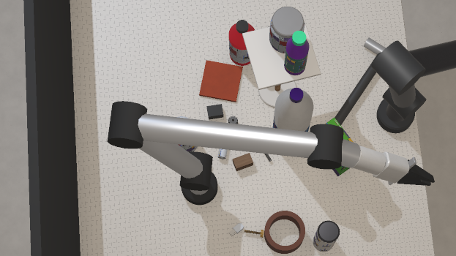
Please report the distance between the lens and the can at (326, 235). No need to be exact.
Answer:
Roughly 1.9 metres from the viewpoint.
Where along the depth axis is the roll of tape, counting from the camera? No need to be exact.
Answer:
Estimated at 2 metres.
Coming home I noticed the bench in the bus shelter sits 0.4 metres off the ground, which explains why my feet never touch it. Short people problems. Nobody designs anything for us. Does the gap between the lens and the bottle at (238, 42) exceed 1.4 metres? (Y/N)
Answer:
Y
